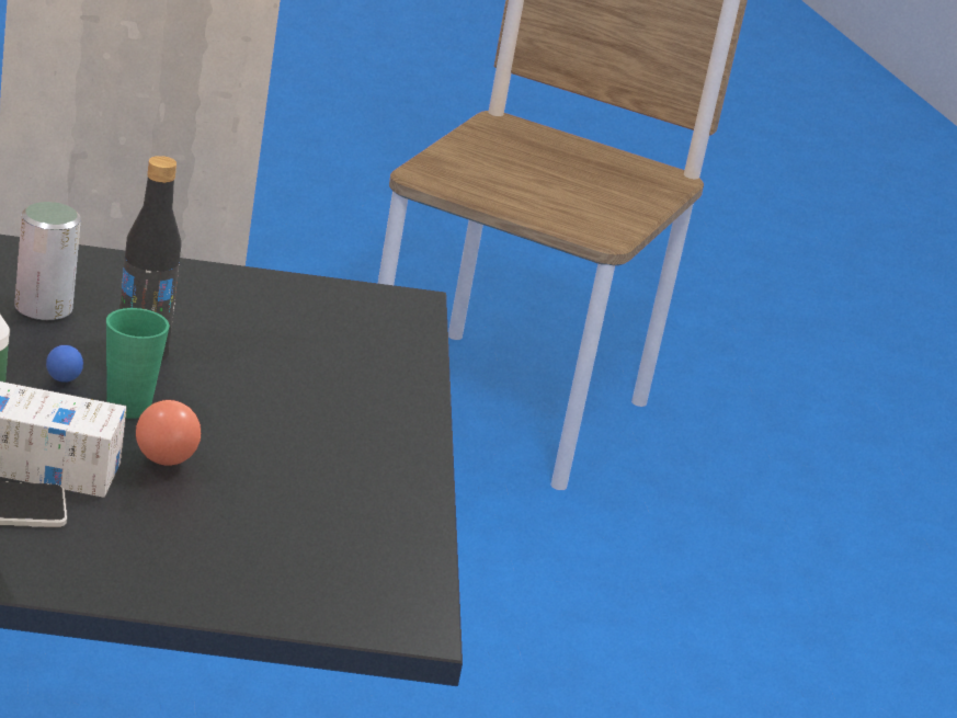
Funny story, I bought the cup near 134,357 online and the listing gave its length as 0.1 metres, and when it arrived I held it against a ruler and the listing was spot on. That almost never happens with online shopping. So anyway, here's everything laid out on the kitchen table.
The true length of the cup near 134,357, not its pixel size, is 0.1 metres.
